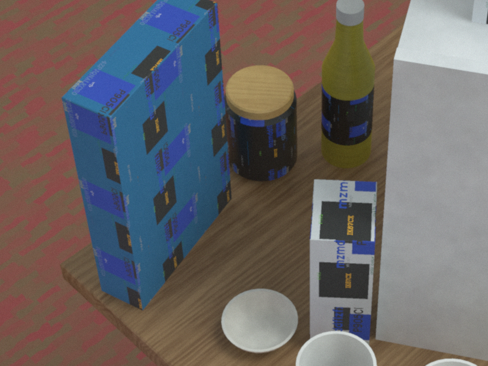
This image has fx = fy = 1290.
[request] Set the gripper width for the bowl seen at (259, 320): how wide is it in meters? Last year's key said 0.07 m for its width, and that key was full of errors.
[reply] about 0.08 m
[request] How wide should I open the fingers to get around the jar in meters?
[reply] about 0.08 m
